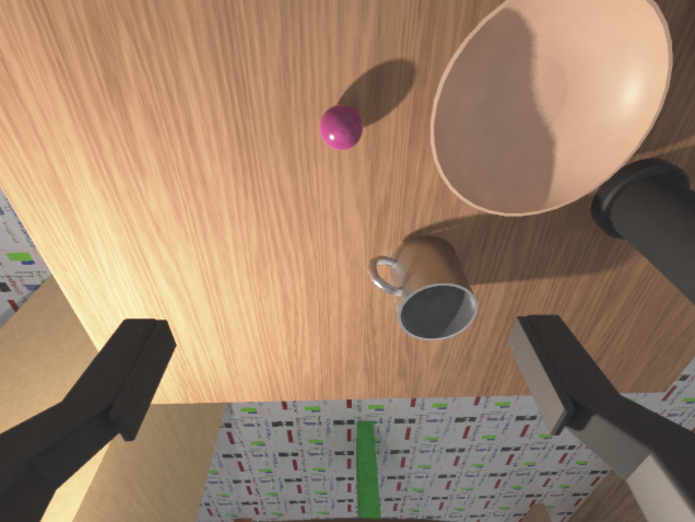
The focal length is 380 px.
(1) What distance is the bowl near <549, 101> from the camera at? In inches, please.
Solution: About 14.1 inches.
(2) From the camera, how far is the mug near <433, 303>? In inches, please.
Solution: About 18.6 inches.
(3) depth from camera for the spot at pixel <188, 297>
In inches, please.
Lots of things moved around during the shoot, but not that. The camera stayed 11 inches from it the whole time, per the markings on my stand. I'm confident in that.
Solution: 11 inches.
